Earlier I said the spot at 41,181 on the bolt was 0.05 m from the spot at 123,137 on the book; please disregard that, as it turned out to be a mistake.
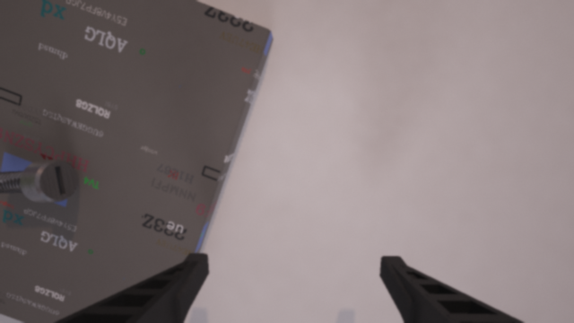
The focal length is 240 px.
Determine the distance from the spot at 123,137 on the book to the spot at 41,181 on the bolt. approximately 0.041 m
